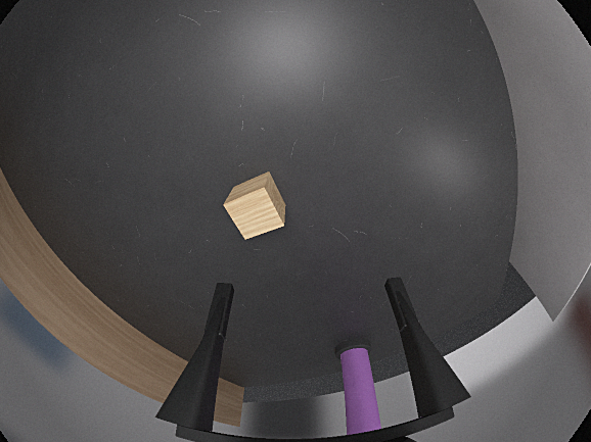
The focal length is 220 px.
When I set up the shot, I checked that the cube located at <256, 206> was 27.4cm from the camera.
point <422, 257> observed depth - 40.5cm
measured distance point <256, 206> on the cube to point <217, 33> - 24.8cm
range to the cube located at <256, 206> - 27.4cm
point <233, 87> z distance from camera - 24.6cm
